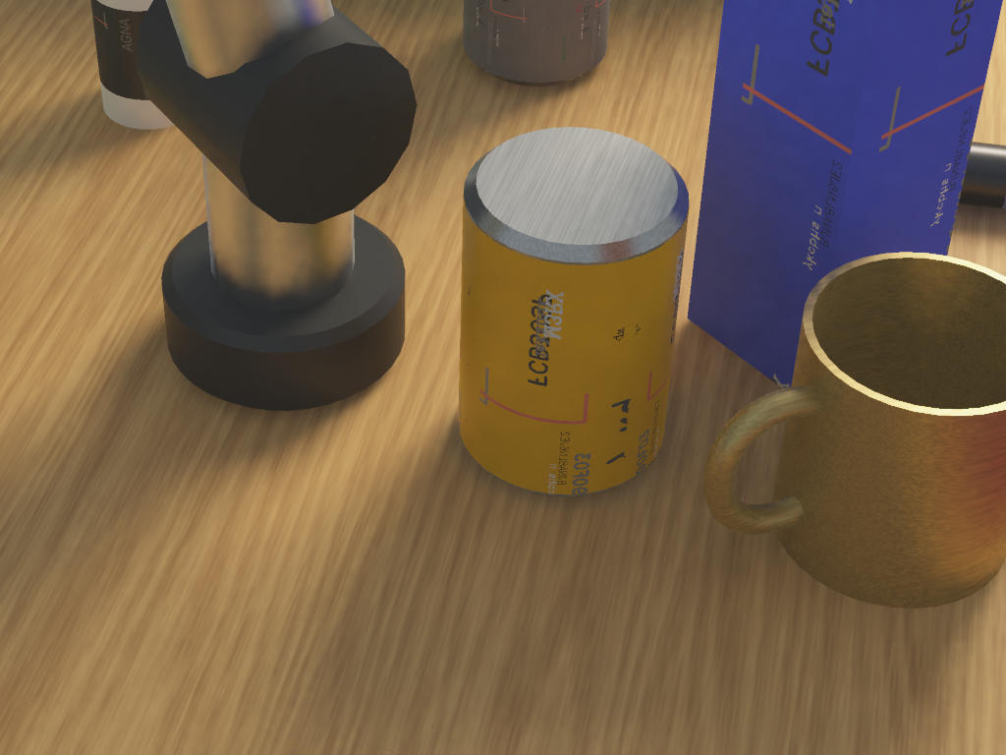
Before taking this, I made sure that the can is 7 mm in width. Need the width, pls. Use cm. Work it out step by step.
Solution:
7 mm can't be right, so I'll go by the picture.
Distance ≈ 68.1 cm
Edge pixels: (461, 299), (675, 323)
Size in pixels = √((675 − 461)² + (323 − 299)²) = 215 px
Focal length ≈ 2040 px
Physical size = distance × size in pixels / focal length = 68.1 × 215 / 2040 = 7.2 cm
